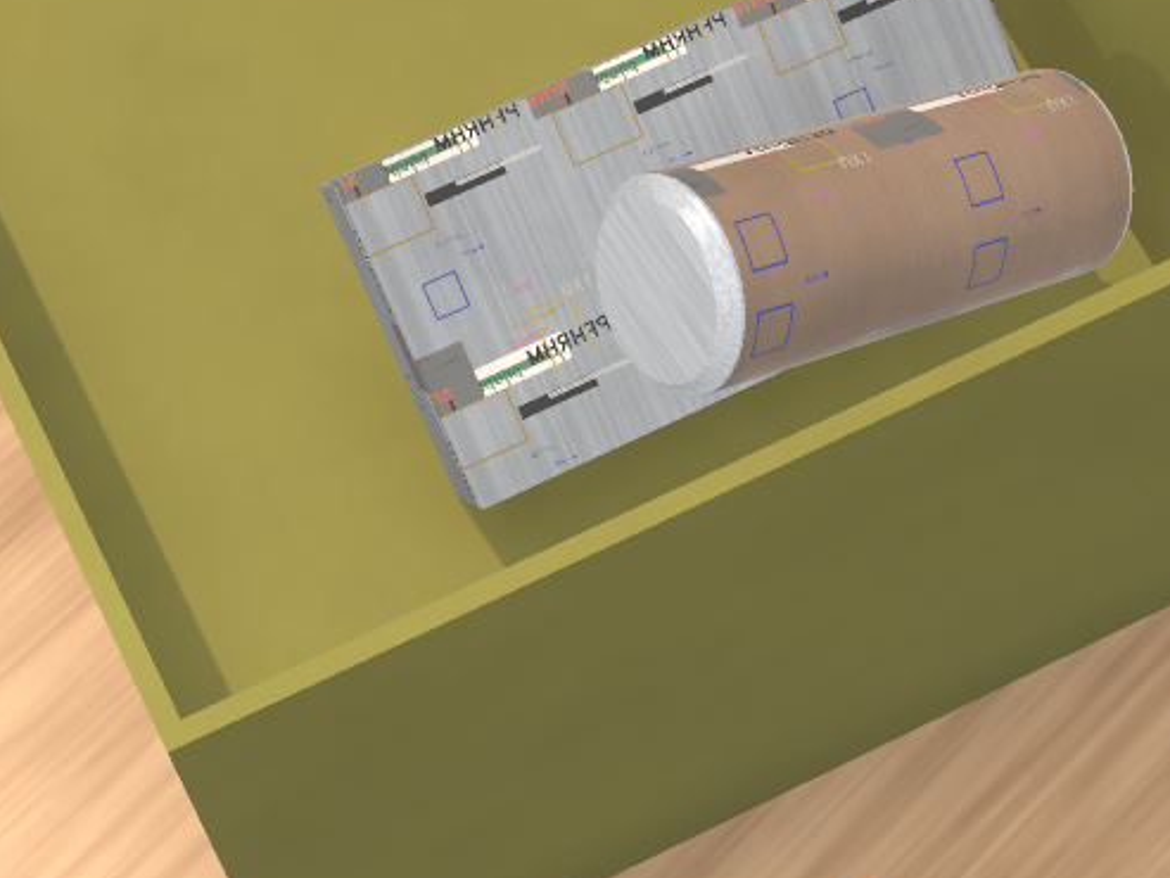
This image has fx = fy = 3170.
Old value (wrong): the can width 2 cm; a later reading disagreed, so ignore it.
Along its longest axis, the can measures 14 cm.
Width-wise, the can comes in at 5 cm.
